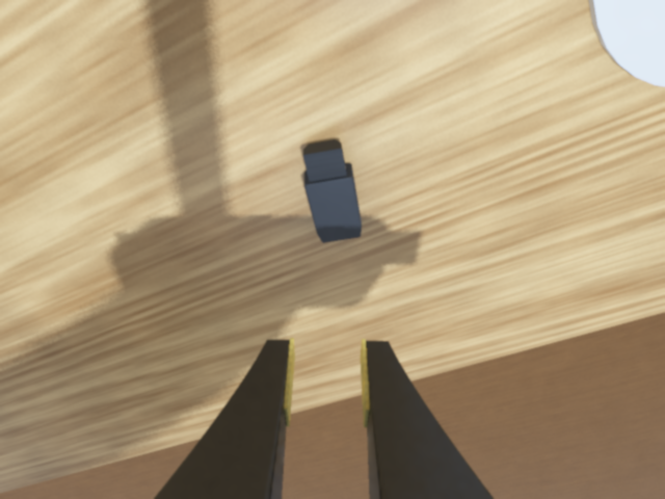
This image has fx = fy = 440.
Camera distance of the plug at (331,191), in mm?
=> Looks like 177 mm.
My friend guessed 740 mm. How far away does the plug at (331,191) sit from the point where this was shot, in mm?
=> 177 mm or so.
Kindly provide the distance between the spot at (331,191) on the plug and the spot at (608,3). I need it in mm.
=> 110 mm or so.
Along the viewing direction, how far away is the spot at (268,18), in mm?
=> Approximately 143 mm.
